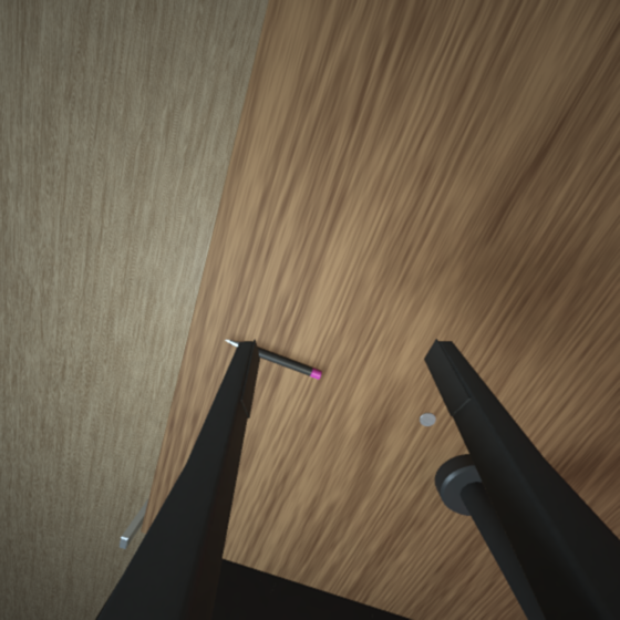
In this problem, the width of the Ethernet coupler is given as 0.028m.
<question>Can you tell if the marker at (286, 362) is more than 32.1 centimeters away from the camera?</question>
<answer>No</answer>
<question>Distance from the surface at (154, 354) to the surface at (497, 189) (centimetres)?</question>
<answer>About 150.5 centimeters.</answer>
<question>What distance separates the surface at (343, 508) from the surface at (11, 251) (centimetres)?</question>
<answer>About 184.9 centimeters.</answer>
